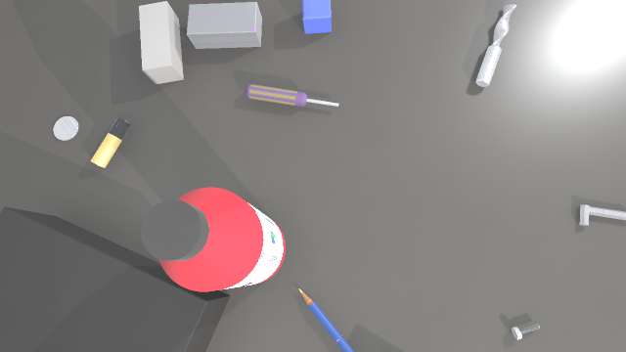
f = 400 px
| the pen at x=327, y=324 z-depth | 34.5 centimeters |
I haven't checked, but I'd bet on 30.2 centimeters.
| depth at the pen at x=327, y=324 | 34.5 centimeters |
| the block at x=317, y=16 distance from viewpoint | 39 centimeters |
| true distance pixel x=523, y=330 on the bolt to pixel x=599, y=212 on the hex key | 12.3 centimeters |
